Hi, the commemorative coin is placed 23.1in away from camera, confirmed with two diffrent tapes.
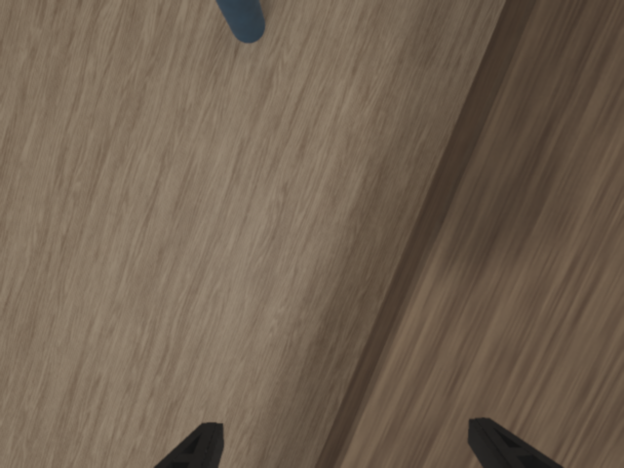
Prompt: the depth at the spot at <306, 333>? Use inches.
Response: 45.4in.

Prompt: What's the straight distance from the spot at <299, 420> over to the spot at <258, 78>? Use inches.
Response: 39.2in.

